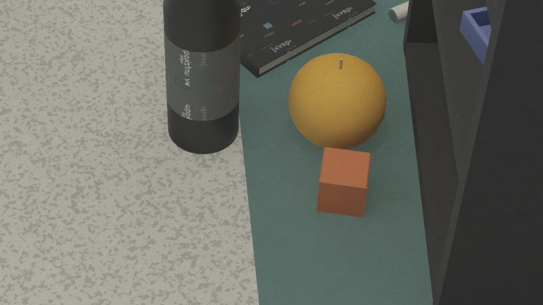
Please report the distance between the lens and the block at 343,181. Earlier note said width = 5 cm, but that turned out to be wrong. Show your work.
Actual span ~ 3.6 cm
Edges: (320, 179), (367, 185)
Apparent span = sqrt((367 - 320)**2 + (185 - 179)**2) = 47 px
Focal length ~ 1150 px
Depth = focal length * actual span / apparent span = 1150 * 3.6 / 47 = 88.1 cm
